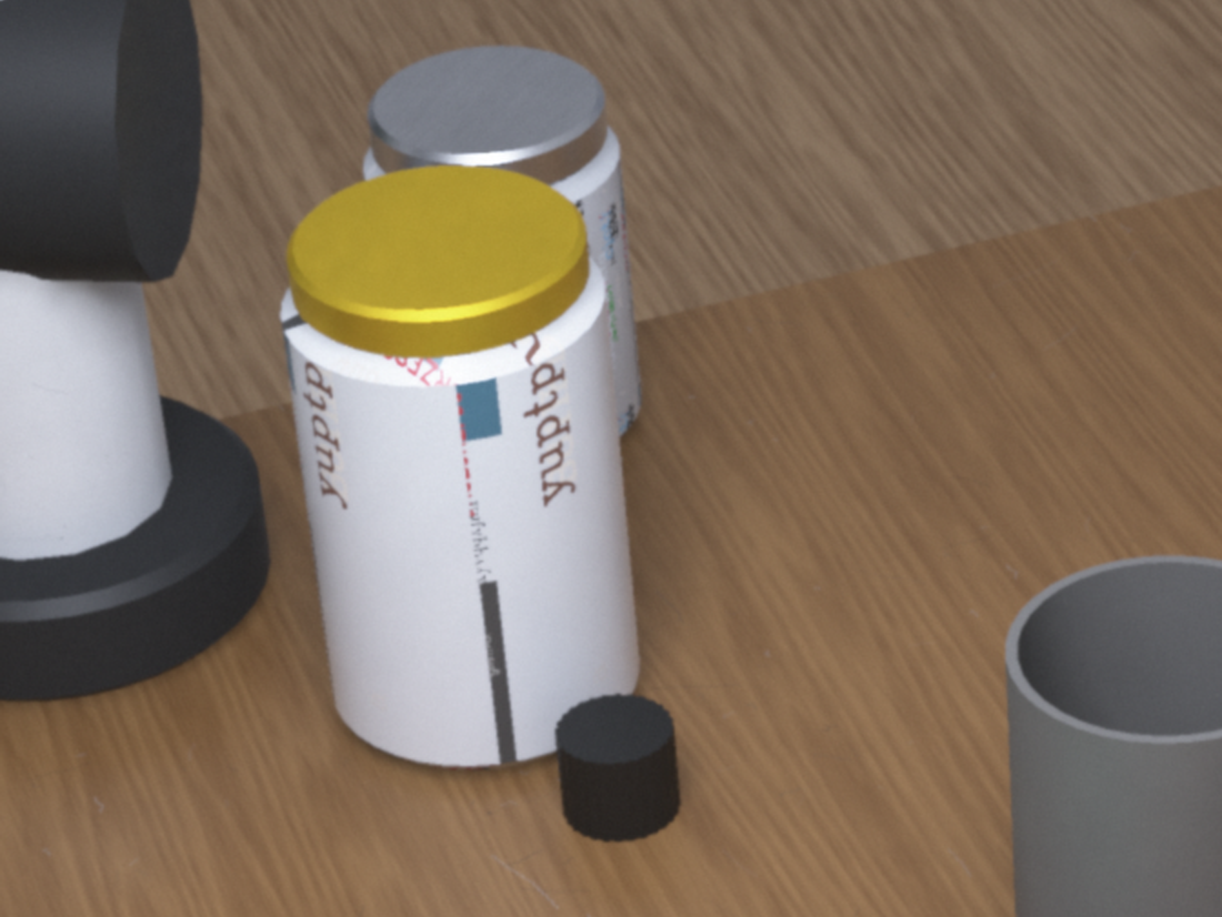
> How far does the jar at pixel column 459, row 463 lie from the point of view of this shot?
It's about 1.33 meters away.
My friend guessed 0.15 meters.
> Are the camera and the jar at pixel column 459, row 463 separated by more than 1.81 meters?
no
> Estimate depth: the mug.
The camera is 1.23 meters from the mug.
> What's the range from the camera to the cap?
Looks like 1.35 meters.
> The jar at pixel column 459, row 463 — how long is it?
Approximately 0.17 meters.
